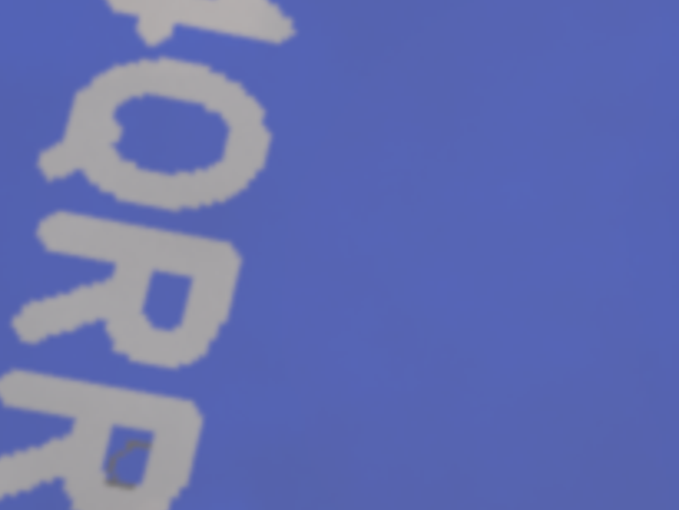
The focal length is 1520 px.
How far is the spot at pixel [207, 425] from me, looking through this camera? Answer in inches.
7 inches
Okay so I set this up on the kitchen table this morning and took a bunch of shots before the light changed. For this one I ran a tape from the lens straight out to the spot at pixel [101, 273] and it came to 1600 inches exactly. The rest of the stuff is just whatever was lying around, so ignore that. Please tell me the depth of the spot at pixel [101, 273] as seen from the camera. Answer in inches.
That 1600 inches doesn't fit this picture. I'd estimate 7 inches.
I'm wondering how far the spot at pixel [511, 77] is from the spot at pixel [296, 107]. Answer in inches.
1 inch
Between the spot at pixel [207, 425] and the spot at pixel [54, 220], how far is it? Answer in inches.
1 inch
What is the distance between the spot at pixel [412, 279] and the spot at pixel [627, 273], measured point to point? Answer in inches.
1 inch
